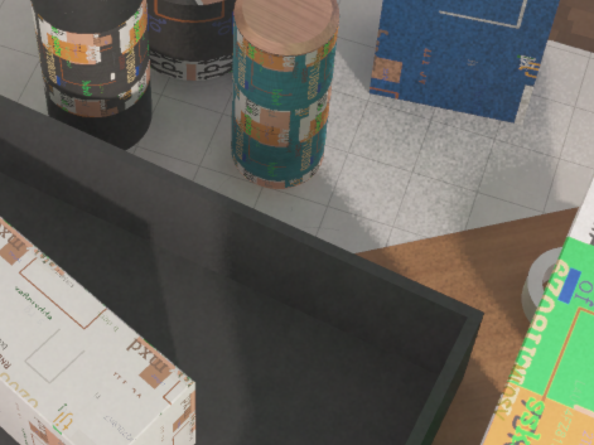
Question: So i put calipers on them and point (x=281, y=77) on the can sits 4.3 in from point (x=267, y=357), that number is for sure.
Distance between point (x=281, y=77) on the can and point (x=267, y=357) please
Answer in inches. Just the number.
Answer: 4.3

